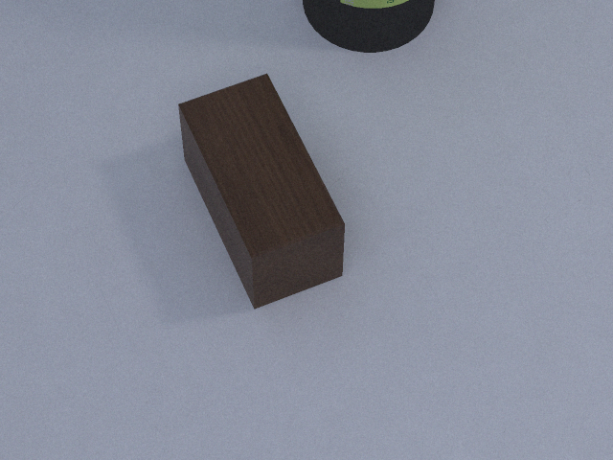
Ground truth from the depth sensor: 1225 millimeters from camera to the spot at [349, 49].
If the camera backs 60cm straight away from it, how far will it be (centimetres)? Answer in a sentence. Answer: That would be 182.5cm.
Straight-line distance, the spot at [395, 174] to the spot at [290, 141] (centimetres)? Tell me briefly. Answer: Straight line: 10.8cm.
